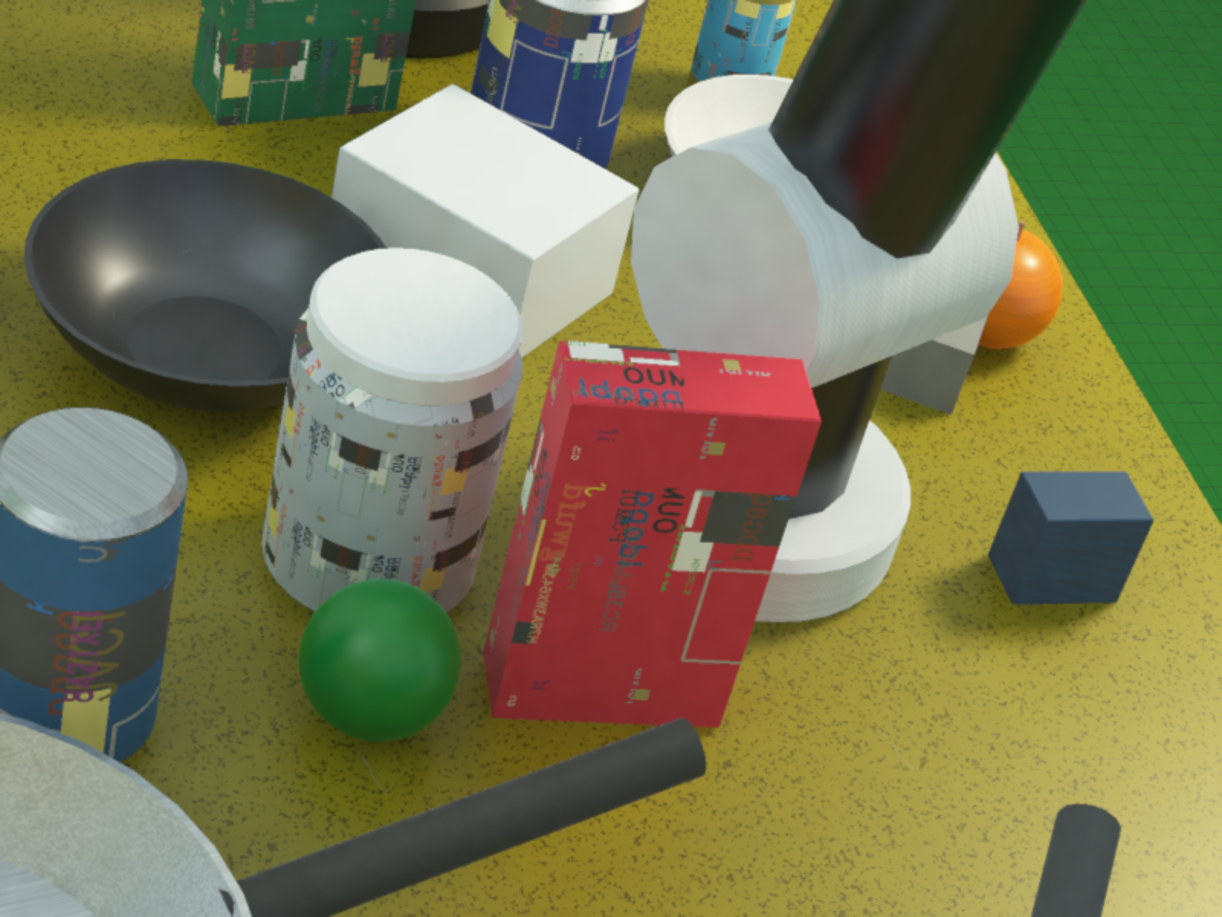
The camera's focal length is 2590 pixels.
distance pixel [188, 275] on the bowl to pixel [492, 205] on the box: 14 cm
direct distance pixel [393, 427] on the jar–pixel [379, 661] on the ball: 8 cm
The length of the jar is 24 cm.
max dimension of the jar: 24 cm
